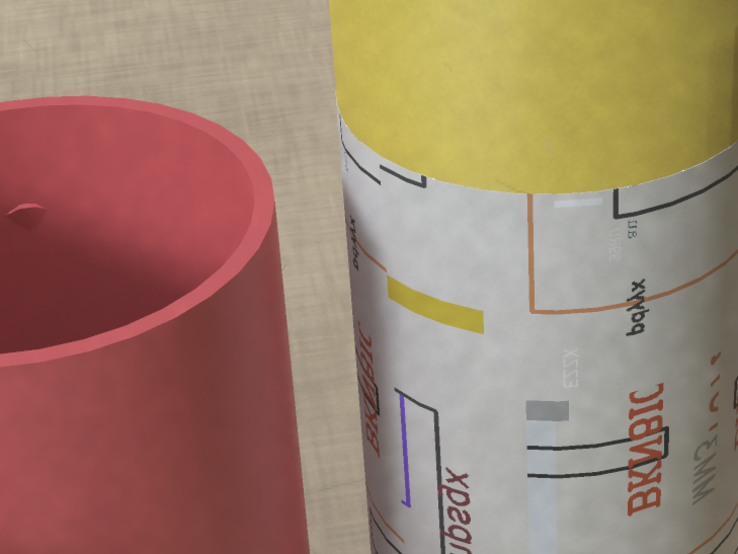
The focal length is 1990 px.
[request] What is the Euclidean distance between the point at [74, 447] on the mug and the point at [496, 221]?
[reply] Roughly 0.068 metres.
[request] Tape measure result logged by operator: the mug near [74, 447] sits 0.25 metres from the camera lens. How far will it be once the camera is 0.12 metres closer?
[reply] 0.13 metres.
